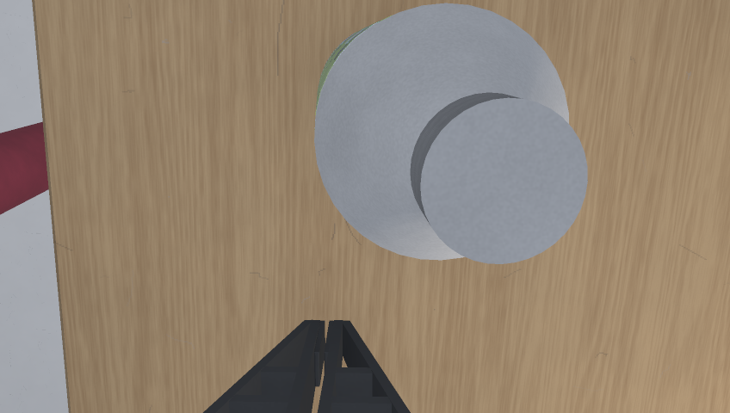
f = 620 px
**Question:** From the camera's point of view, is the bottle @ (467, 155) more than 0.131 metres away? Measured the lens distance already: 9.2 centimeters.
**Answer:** Nope

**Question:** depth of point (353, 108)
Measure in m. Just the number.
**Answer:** 0.126

